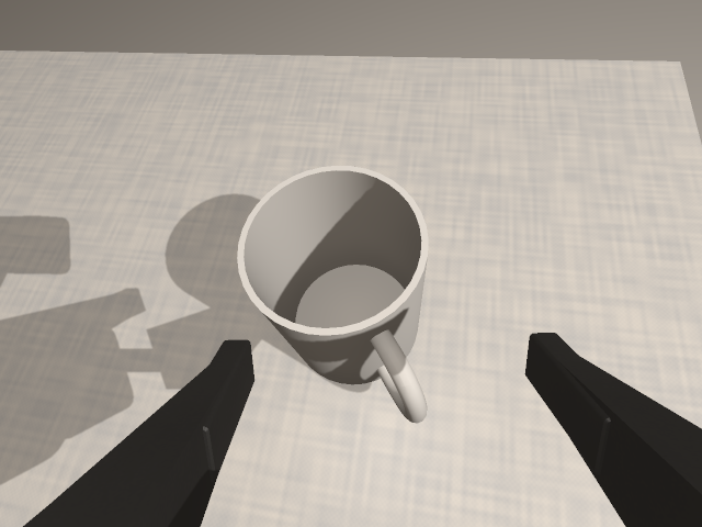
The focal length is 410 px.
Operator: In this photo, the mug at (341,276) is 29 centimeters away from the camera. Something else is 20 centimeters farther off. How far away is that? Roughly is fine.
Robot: 49 centimeters
